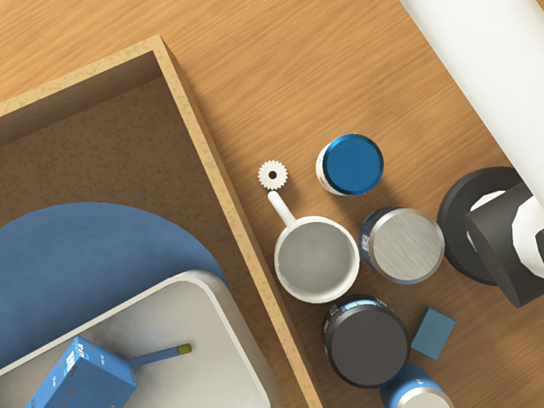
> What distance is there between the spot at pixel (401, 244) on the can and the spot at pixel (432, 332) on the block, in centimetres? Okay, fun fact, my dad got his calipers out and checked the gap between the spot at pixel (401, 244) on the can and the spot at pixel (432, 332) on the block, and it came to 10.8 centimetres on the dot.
10.8
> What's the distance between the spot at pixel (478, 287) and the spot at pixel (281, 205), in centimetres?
16.4
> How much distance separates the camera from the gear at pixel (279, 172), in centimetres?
78.3
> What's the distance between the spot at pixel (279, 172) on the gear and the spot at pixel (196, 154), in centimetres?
6.2
